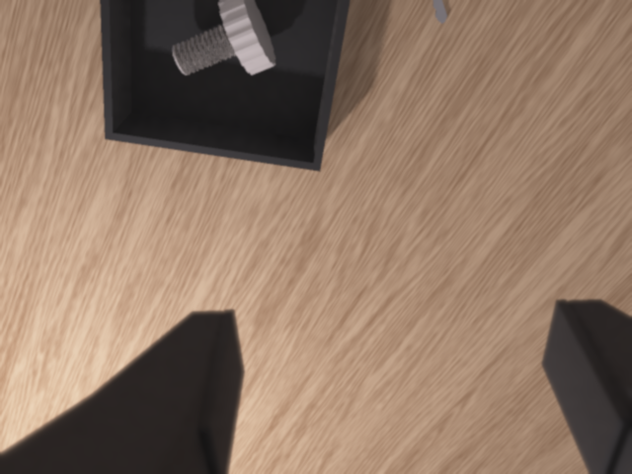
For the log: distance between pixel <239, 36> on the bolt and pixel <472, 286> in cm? around 27.8 cm
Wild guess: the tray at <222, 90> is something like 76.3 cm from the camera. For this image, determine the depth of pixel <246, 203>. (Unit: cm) around 44 cm
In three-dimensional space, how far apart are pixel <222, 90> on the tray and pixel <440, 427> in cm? around 38.4 cm
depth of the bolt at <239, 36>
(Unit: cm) around 32.7 cm
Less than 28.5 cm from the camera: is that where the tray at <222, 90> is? no
